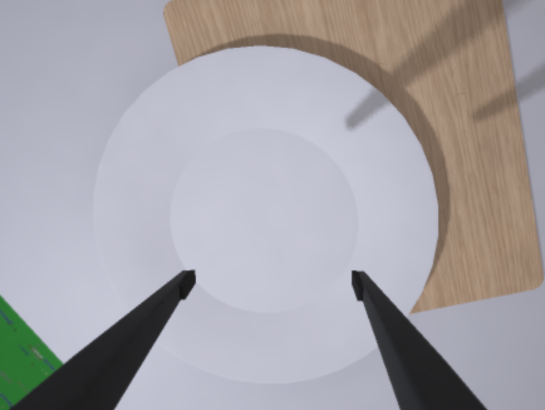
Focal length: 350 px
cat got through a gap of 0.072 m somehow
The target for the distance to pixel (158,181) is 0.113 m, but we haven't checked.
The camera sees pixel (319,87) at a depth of 0.234 m.
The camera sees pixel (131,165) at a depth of 0.26 m.
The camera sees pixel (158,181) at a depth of 0.266 m.
